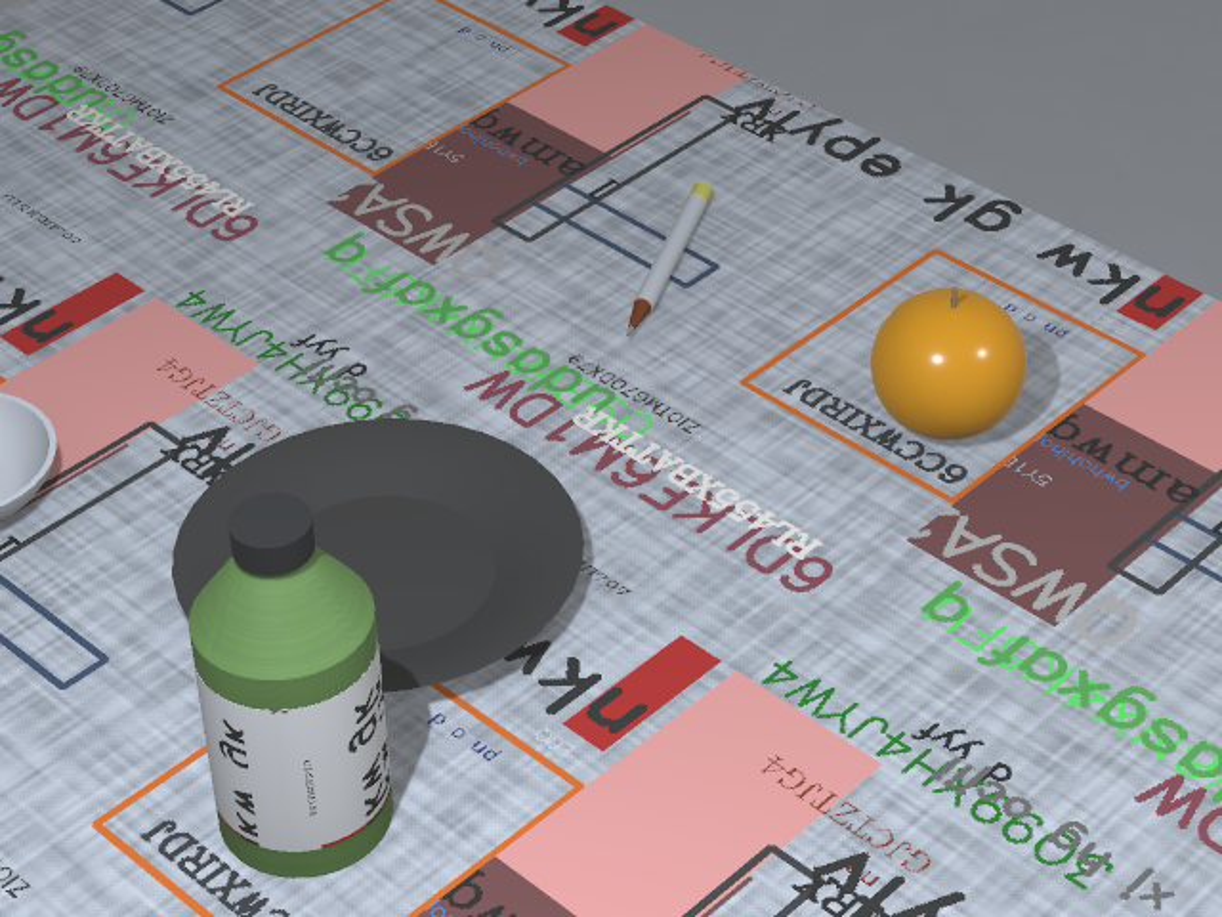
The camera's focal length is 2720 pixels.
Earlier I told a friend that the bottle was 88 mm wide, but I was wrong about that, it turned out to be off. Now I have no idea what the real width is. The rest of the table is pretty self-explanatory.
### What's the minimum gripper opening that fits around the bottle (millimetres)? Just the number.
66

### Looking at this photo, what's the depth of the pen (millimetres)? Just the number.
1322

